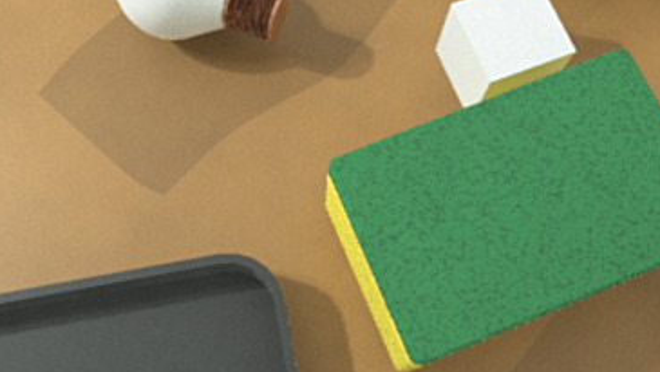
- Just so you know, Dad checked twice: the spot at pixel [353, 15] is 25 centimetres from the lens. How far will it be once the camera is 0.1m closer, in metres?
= 0.15
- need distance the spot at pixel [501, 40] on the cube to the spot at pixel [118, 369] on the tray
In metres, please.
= 0.152
